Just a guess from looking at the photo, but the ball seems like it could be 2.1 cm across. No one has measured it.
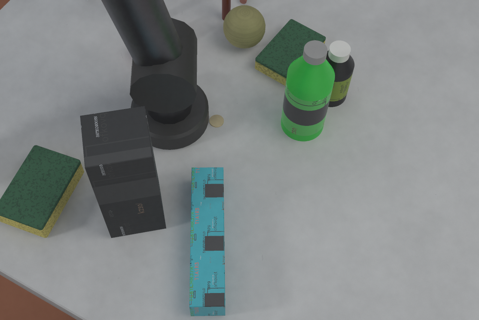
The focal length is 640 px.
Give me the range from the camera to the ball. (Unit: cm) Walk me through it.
Physical size ≈ 6.5 cm
Endpoints: (229, 41), (259, 11)
Size in pixels = √((259 - 229)² + (41 - 11)²) = 42 px
Distance = focal length · physical size / size in pixels = 640 · 6.5 / 42 = 99.0 cm
